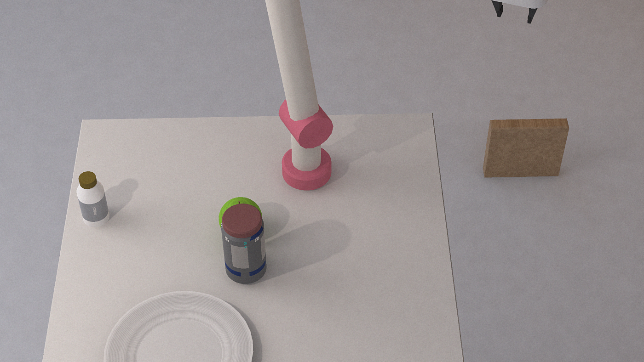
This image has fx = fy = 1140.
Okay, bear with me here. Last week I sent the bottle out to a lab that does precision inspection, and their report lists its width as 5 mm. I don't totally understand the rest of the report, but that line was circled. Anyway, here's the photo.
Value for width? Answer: That 5 mm doesn't fit this picture. I'd estimate 5 cm.
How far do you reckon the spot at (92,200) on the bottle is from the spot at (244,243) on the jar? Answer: Straight line: 31 cm.
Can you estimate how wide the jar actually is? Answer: 7 cm, roughly.
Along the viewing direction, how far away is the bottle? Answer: I'd estimate 199 cm.
